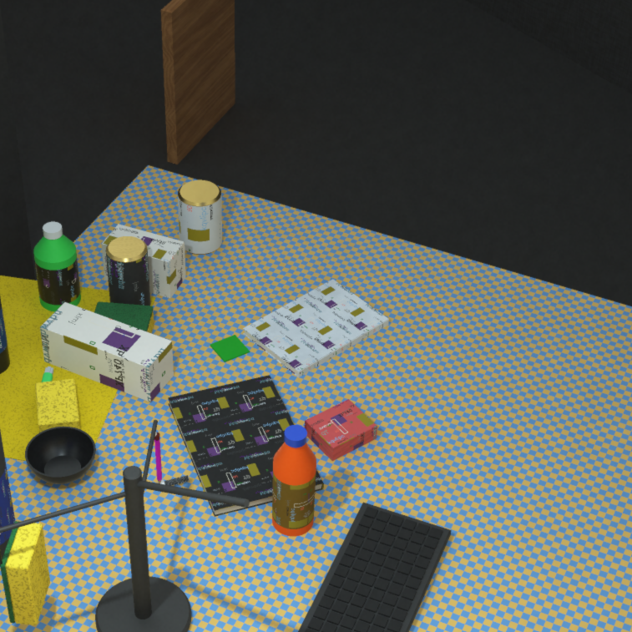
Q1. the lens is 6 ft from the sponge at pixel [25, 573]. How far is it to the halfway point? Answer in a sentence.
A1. Going by the figure you gave, it's 3 ft.

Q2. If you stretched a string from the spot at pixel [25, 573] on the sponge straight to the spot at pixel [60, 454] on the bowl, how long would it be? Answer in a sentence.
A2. The Euclidean distance from the spot at pixel [25, 573] on the sponge to the spot at pixel [60, 454] on the bowl measures 1.5 ft.

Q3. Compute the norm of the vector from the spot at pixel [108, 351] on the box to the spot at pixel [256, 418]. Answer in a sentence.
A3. The segment joining the spot at pixel [108, 351] on the box and the spot at pixel [256, 418] has a length of 0.9 ft.

